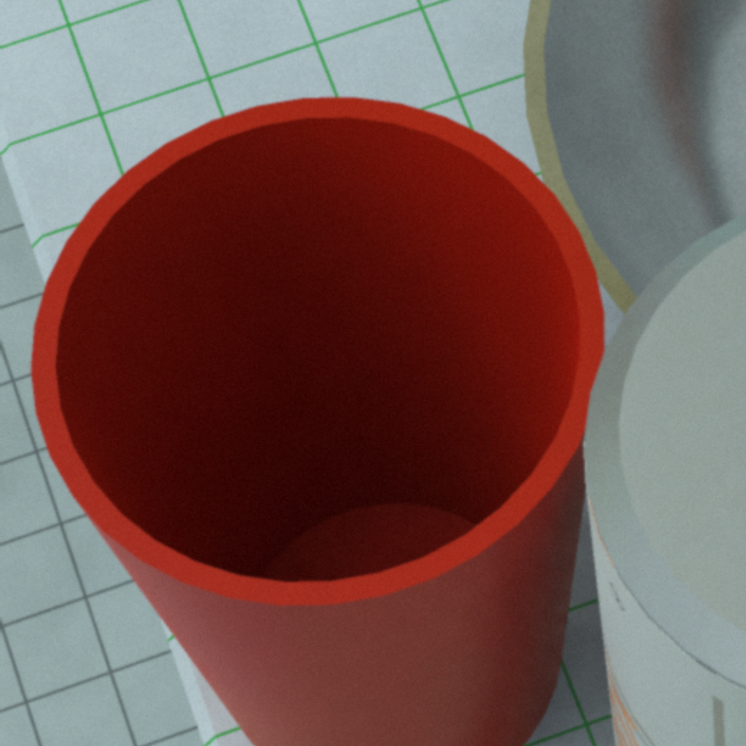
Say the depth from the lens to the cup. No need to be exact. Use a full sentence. The cup sits 51cm from the camera.
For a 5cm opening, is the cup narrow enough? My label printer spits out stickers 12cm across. No.
